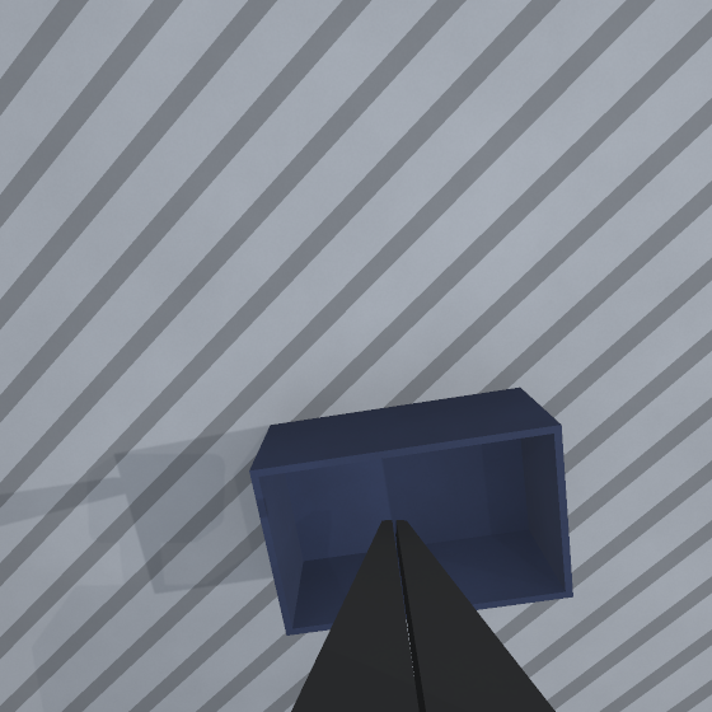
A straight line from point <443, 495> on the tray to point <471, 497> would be 1.1 centimeters long.
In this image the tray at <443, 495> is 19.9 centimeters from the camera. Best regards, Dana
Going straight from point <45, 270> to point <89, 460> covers 7.5 centimeters.
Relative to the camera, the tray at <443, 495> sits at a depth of 19.9 centimeters.
